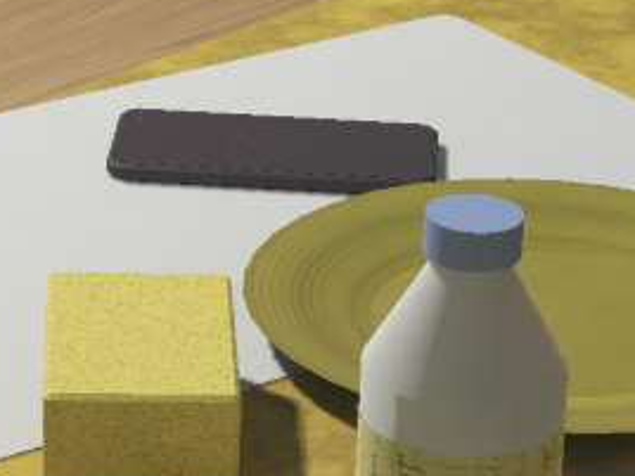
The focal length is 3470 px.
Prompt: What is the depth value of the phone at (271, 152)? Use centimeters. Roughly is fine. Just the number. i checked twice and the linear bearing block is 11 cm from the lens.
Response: 150

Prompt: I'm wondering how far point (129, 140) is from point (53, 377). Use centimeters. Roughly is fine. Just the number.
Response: 31

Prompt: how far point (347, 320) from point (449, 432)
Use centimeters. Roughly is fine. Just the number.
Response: 30

